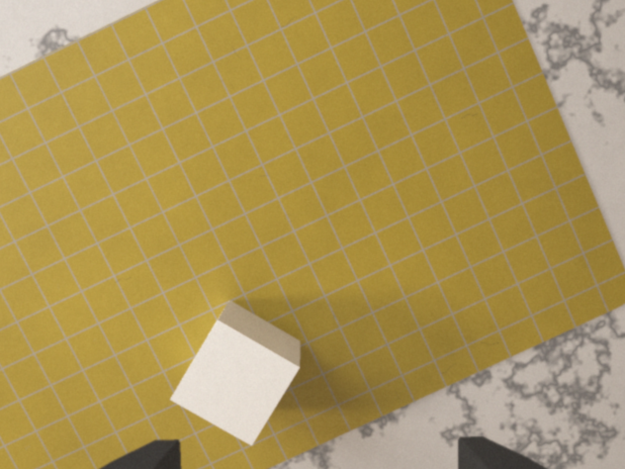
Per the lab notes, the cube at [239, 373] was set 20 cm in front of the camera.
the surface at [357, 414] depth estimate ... 23.5 cm
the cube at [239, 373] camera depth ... 20 cm
